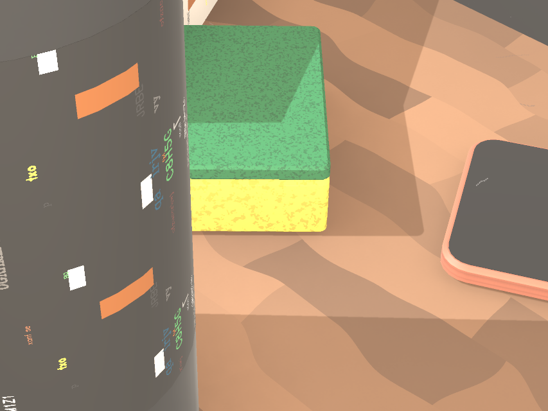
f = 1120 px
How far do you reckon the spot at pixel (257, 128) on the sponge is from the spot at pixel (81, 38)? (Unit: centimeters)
19 centimeters
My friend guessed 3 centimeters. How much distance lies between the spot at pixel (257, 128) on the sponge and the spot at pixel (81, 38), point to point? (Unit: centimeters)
19 centimeters
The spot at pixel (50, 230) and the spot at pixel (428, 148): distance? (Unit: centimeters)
23 centimeters
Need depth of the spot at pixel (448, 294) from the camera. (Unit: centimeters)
38 centimeters
